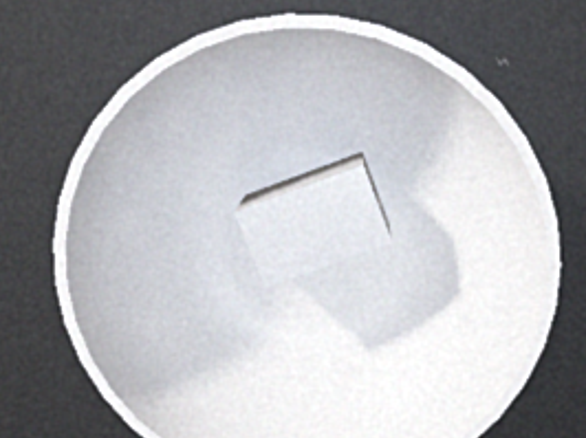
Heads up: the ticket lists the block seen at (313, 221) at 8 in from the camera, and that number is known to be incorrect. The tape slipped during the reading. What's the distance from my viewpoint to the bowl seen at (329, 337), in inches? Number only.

10.1

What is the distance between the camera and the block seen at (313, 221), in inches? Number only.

8.8

